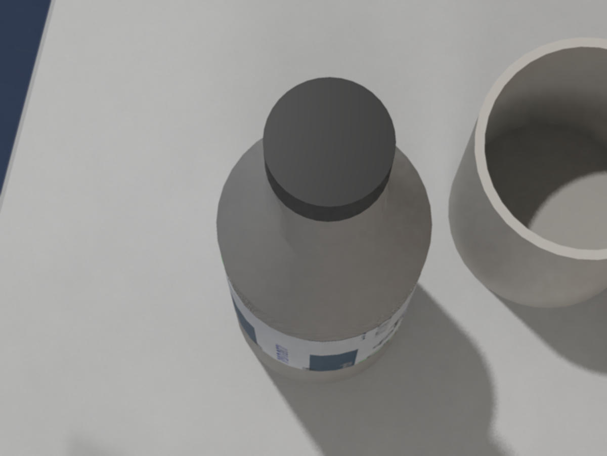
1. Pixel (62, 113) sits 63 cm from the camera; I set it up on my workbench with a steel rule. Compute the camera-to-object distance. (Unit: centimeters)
You said it's 63 cm.
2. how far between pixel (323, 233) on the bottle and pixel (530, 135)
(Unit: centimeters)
22.4 cm
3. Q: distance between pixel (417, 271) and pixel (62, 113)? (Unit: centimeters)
I get 20.2 cm.
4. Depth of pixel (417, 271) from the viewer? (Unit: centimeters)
47.6 cm from the camera.
